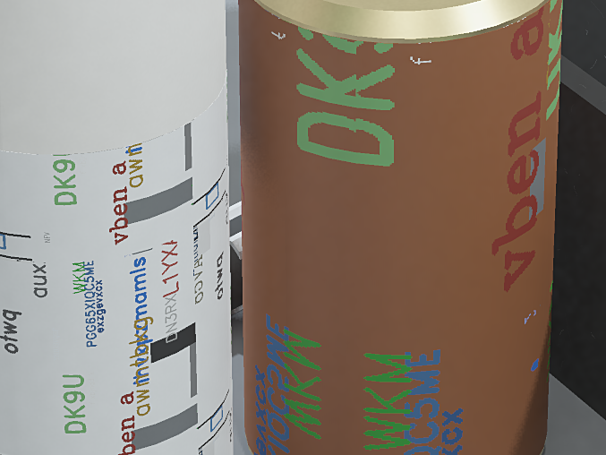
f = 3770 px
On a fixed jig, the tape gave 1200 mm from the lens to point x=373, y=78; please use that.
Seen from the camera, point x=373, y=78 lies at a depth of 1200 mm.
